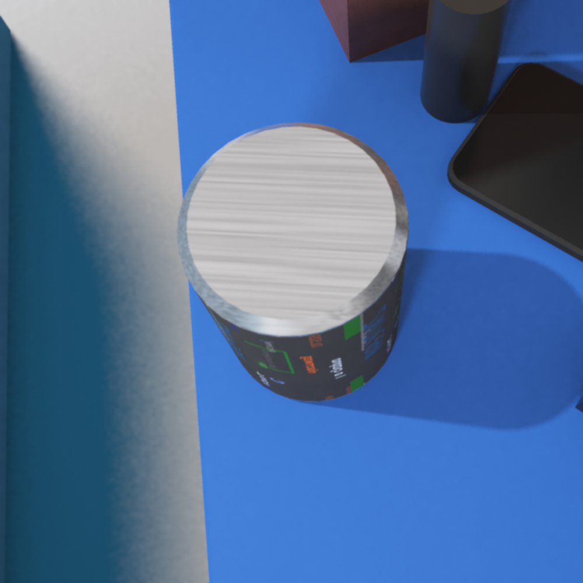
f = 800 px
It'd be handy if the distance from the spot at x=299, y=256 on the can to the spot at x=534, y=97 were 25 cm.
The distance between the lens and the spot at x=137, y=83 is 112.4 cm.
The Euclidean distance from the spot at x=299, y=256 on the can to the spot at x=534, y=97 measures 18.4 cm.
